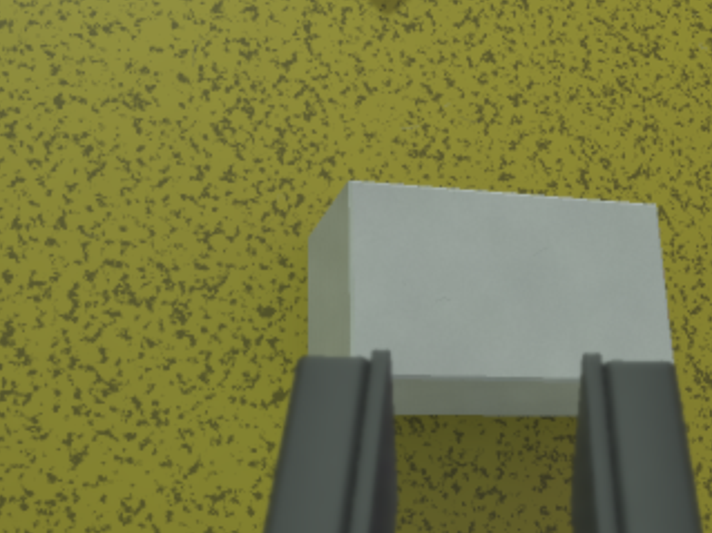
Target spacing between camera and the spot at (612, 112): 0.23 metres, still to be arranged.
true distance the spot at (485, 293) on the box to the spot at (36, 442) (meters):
0.1
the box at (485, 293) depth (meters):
0.26
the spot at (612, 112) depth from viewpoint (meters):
0.33
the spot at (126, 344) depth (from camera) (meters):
0.28
